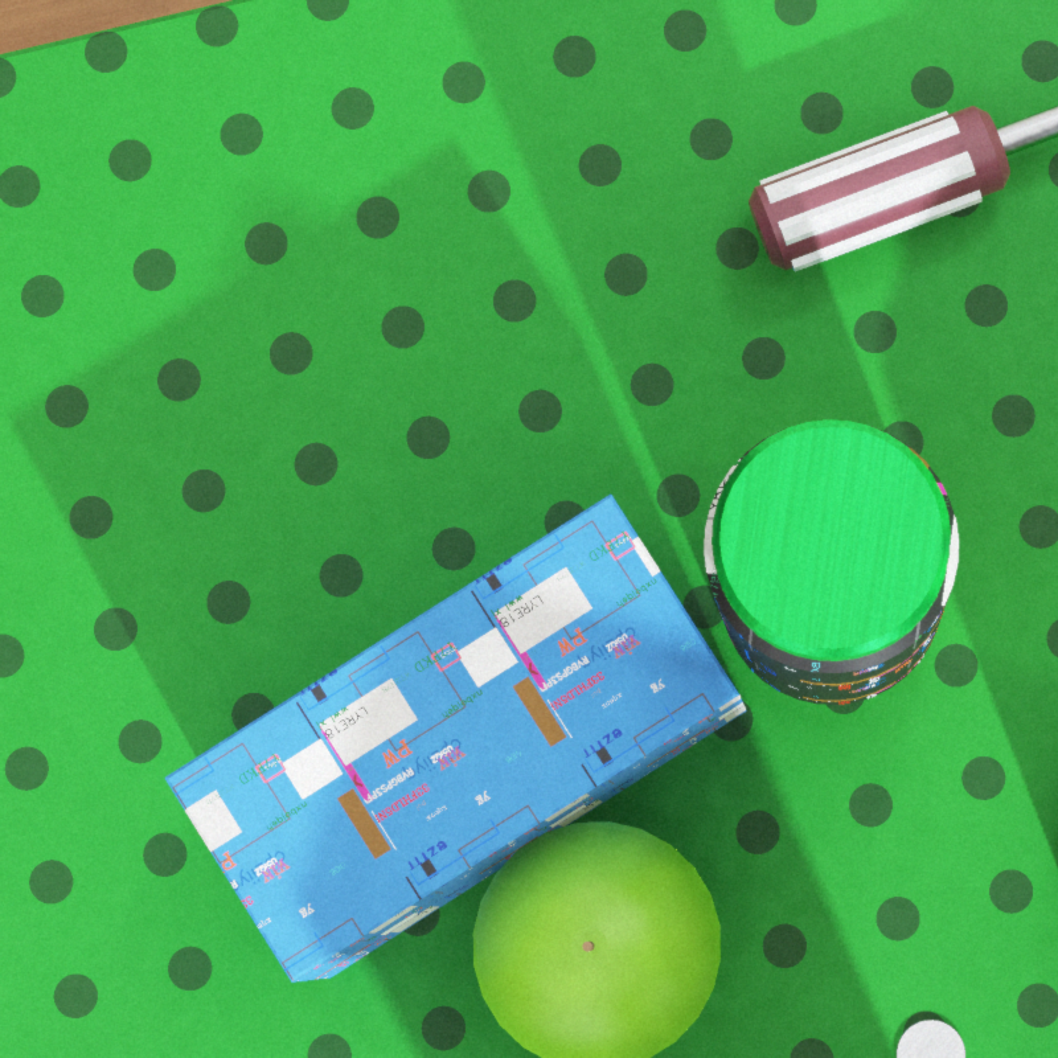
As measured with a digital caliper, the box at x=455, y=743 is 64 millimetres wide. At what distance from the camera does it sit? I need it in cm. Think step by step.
Physical span = 6.4 cm (given)
Endpoints: (387, 636), (521, 847)
Apparent span = √((521 − 387)² + (847 − 636)²) = 250 px
Focal length ≈ 3660 px
Depth = focal length × physical span ÷ apparent span = 3660 × 6.4 ÷ 250 = 93.7 cm
